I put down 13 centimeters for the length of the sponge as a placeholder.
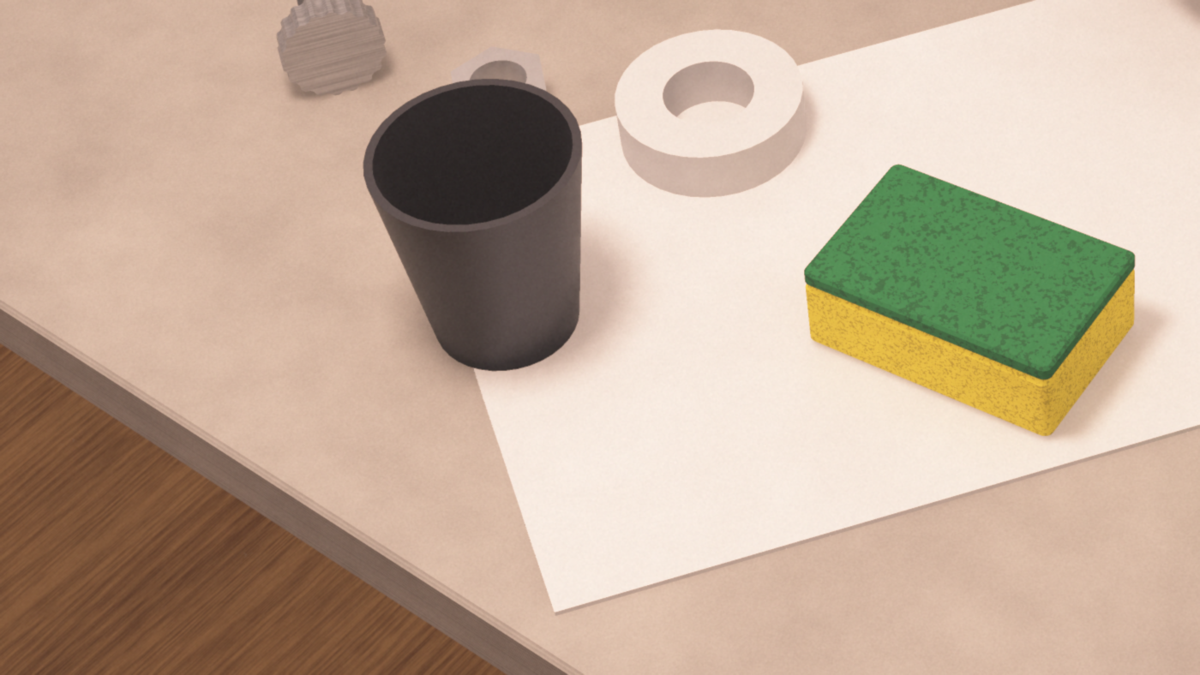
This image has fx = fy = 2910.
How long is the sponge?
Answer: 9.6 centimeters.
